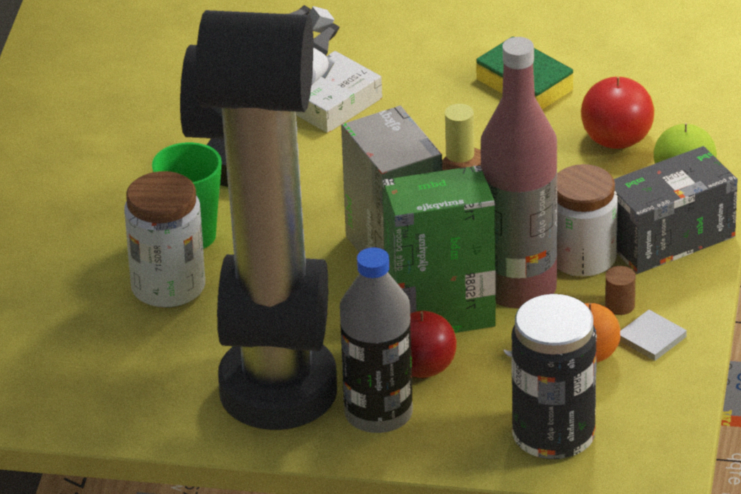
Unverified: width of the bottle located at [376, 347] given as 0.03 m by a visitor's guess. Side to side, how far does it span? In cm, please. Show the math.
Distance ≈ 368.8 cm
Edges: (341, 341), (410, 339)
Span in the image = sqrt((410 - 341)^2 + (341 - 339)^2) = 69 px
Focal length ≈ 3840 px
Real span = distance * span in the image / focal length = 368.8 * 69 / 3840 = 6.6 cm
